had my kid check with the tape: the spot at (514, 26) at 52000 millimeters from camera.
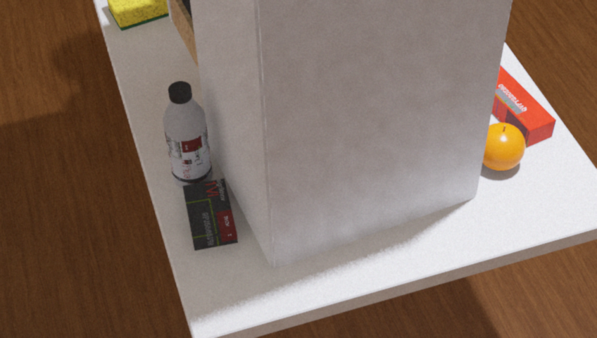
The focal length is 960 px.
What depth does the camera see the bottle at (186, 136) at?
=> approx. 1265 millimeters
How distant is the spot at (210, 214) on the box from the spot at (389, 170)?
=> approx. 254 millimeters
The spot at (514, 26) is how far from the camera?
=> Roughly 2507 millimeters. The 52000 millimeters figure must have the wrong number or unit.
